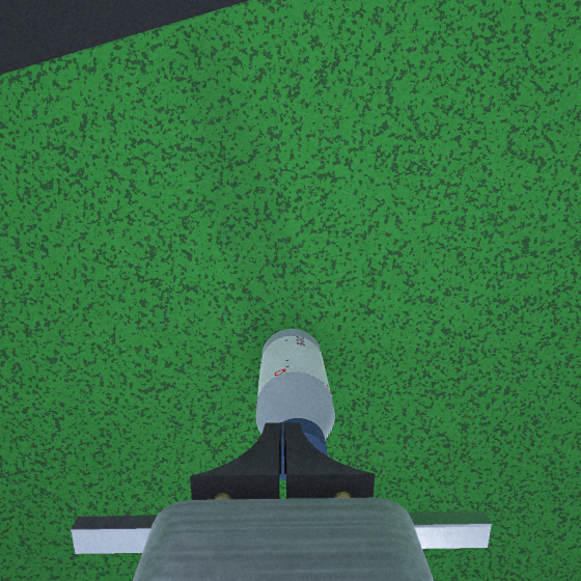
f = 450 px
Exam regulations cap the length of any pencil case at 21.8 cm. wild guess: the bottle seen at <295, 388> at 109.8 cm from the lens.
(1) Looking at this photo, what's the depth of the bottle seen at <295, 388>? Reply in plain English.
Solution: Roughly 25.4 cm.
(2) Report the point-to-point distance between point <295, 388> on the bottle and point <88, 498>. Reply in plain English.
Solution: About 24.5 cm apart.
